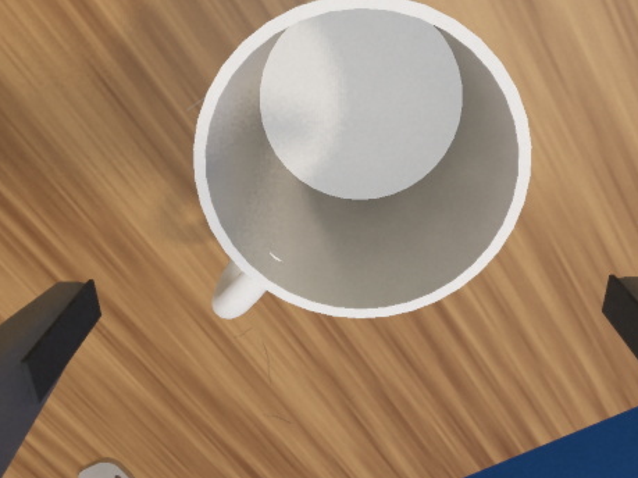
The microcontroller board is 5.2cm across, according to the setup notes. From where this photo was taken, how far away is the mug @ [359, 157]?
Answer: Roughly 23.5cm.
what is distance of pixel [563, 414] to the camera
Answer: Roughly 29cm.
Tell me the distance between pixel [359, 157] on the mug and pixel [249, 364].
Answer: Roughly 12.3cm.
